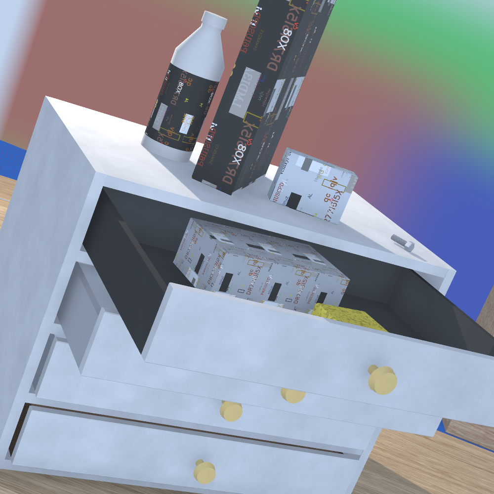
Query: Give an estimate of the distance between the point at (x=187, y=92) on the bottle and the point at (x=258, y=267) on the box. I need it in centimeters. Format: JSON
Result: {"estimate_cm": 26.5}
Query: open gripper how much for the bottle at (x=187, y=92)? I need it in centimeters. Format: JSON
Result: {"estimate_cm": 6.4}
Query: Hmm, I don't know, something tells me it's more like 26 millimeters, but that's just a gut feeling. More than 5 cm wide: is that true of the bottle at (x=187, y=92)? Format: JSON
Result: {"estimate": true}
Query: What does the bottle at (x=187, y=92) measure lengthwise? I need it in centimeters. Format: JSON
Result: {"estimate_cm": 18.6}
